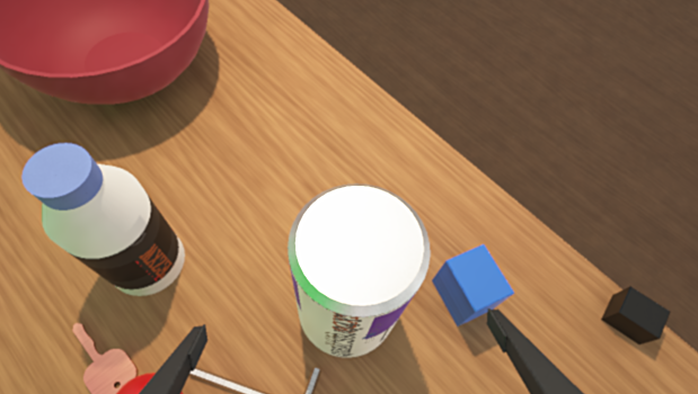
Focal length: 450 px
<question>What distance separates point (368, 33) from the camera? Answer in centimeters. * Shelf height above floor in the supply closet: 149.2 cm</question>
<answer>177.2 cm</answer>
